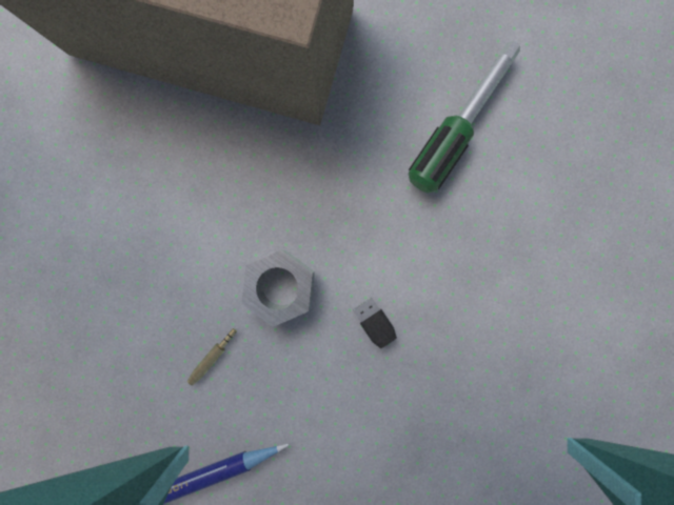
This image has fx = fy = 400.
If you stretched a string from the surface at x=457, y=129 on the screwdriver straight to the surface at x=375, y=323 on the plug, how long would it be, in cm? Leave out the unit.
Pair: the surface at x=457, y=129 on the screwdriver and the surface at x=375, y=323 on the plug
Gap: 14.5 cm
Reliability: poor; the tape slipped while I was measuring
12.2
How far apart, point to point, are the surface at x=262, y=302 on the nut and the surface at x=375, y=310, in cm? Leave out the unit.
6.7
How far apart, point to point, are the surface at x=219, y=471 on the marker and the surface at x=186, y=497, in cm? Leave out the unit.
3.4
